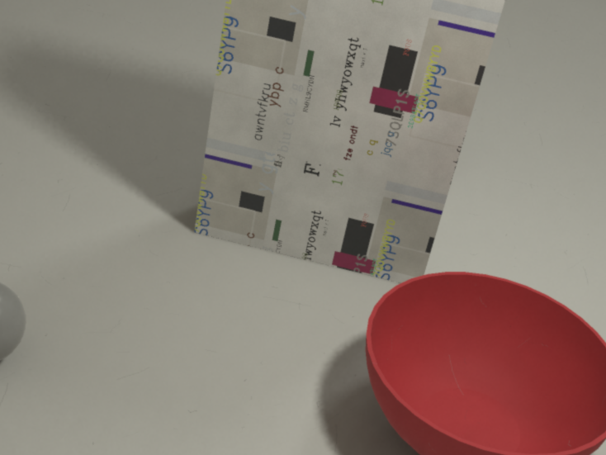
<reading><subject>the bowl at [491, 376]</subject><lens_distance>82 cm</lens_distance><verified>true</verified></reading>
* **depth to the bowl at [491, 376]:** 82 cm.
